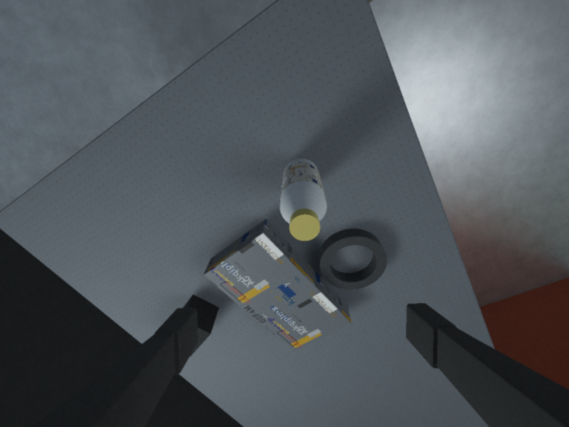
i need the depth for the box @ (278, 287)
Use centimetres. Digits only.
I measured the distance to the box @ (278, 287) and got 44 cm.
44
